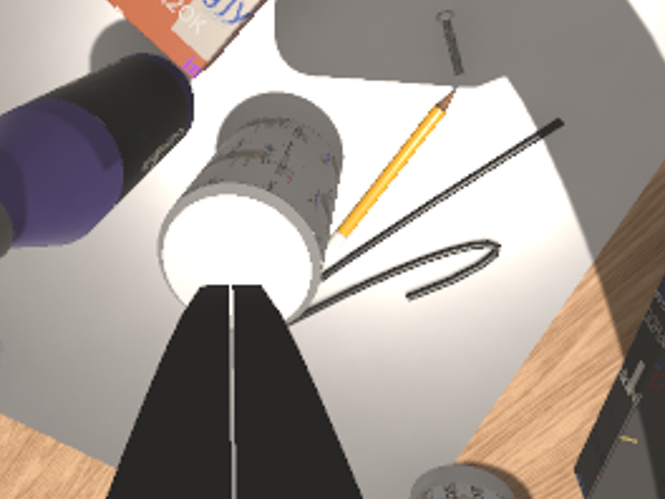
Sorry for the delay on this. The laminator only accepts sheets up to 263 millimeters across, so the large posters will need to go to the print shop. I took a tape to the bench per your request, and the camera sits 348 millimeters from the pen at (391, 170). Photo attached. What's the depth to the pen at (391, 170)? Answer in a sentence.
The stated value is 348 millimeters.
